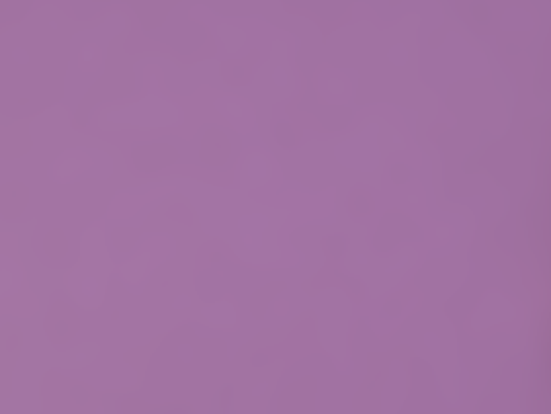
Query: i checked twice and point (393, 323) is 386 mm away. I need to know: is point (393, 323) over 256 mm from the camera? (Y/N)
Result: Y.
